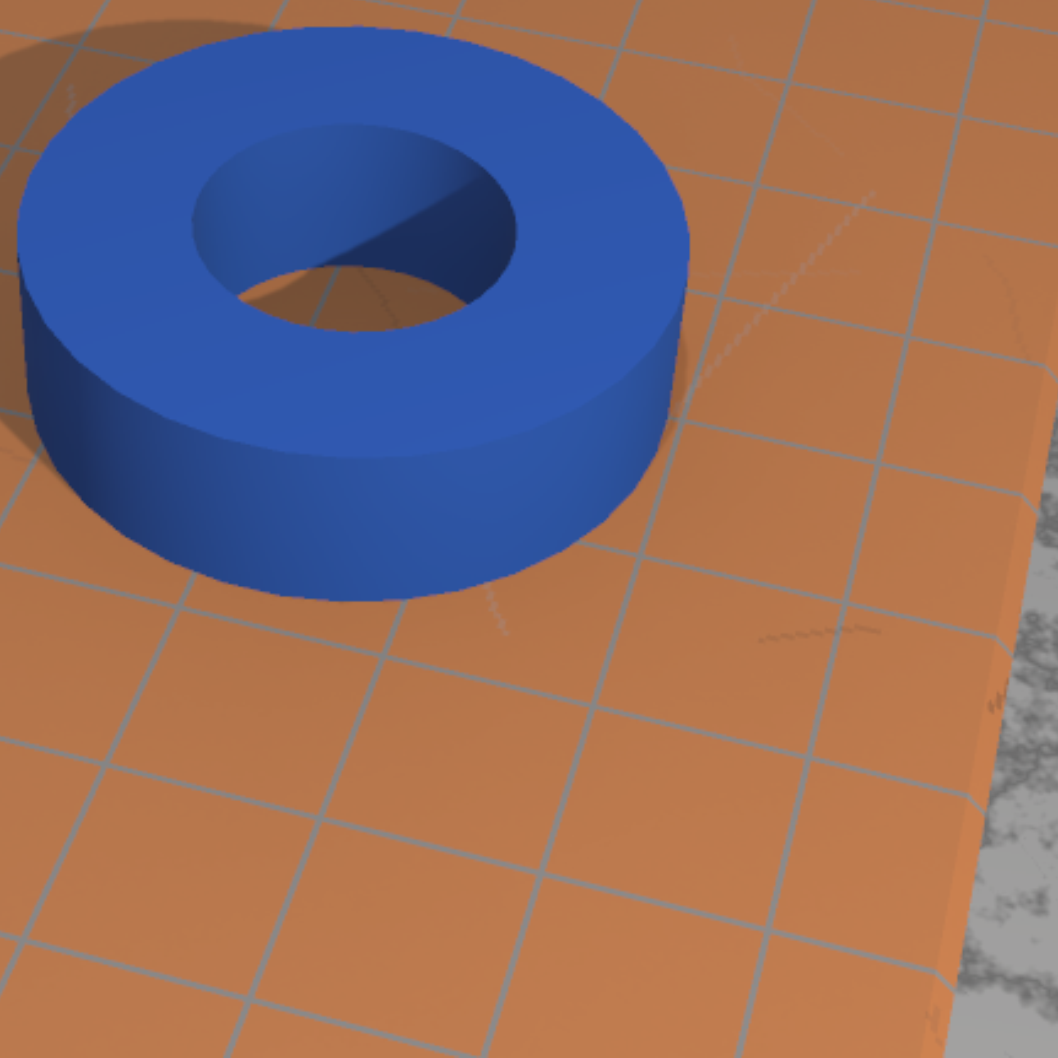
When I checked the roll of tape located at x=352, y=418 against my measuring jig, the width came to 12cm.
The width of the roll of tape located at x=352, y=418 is 12cm.
